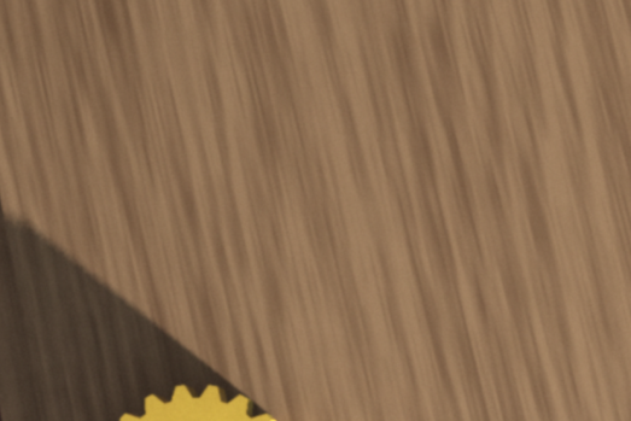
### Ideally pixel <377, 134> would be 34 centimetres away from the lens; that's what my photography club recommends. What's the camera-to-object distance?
45 centimetres

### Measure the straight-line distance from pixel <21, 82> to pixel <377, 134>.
9 centimetres

